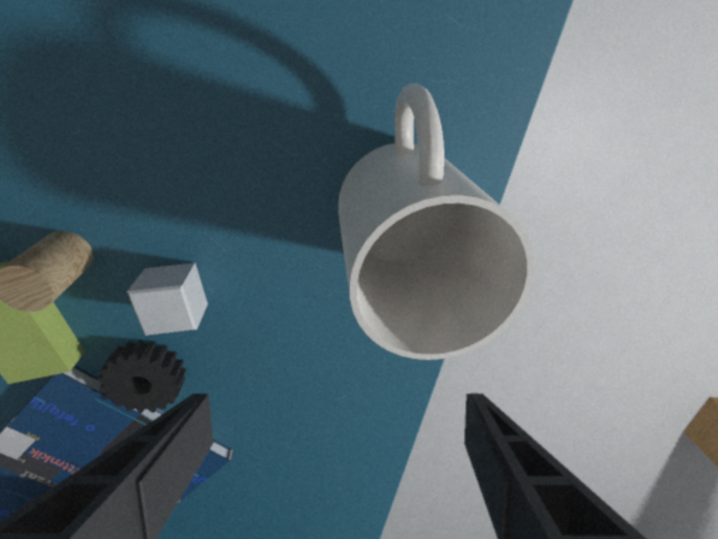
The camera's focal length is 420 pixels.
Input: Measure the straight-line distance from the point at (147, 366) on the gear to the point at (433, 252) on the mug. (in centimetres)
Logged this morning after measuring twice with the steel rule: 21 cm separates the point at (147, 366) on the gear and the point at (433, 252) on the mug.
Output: The answer is 21 cm.
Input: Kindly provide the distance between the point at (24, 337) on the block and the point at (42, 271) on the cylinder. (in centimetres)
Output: It comes to 7.4 cm.
